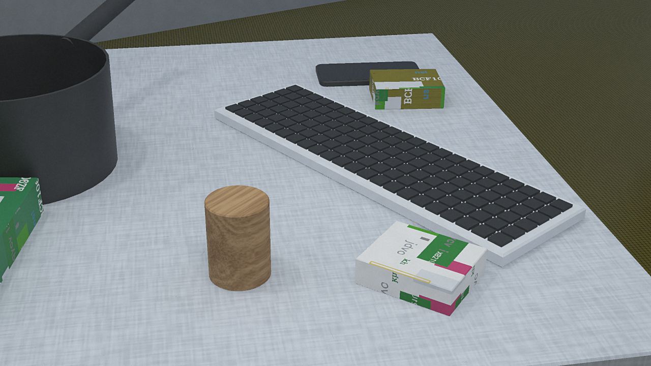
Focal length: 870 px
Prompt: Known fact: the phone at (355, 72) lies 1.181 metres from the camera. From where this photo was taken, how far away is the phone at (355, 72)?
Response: 1.181 metres

